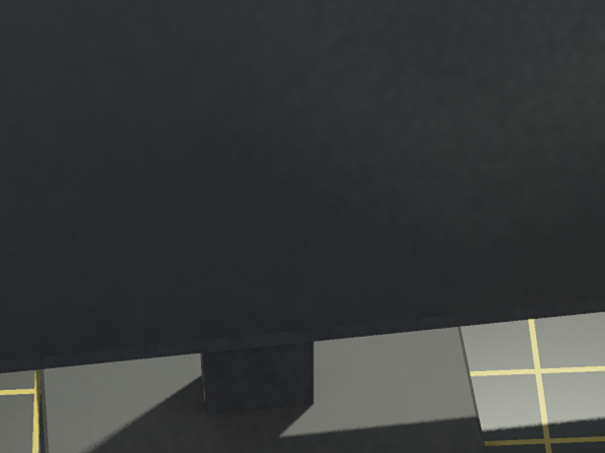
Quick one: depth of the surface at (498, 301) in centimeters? 110.5
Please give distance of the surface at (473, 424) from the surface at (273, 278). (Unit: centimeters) 15.8
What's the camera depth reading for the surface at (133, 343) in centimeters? 109.5
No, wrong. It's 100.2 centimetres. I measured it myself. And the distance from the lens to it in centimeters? 100.2
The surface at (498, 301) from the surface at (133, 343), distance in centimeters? 16.1
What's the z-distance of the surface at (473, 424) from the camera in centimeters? 106.5
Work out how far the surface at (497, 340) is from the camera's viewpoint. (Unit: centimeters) 110.6
